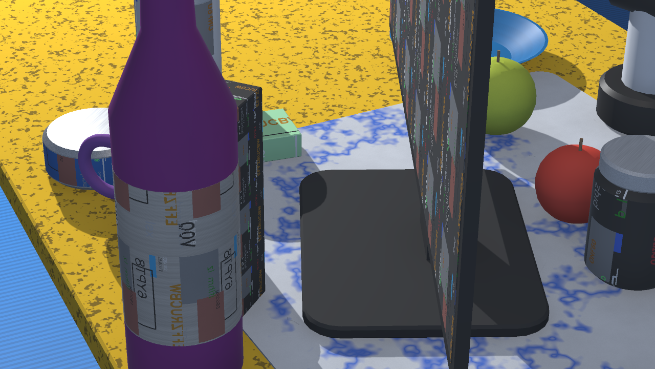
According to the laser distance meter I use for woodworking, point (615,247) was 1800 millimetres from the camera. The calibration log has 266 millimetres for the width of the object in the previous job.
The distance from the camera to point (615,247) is 1800 millimetres.
